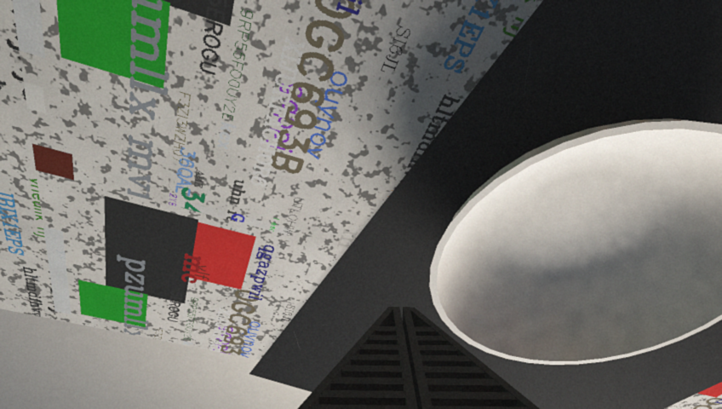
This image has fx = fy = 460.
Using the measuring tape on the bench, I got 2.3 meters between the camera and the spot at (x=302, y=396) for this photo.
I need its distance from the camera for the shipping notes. 2.3 meters
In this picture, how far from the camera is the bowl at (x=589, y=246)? approximately 0.225 meters
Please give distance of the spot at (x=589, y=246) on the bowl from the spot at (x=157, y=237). approximately 0.214 meters
